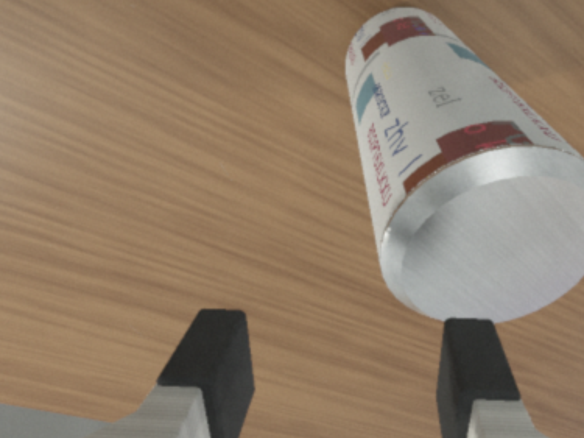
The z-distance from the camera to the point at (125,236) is 0.27 m.
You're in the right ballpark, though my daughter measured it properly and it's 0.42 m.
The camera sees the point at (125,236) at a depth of 0.42 m.
